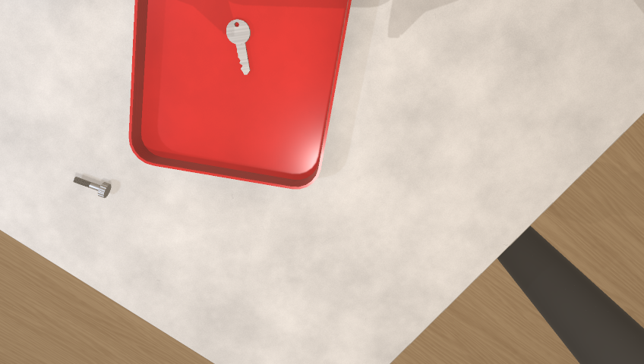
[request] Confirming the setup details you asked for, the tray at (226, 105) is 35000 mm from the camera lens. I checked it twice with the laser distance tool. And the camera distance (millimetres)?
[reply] Roughly 403 mm. The 35000 mm figure must have the wrong number or unit.
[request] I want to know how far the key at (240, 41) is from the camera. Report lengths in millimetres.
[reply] About 383 mm.
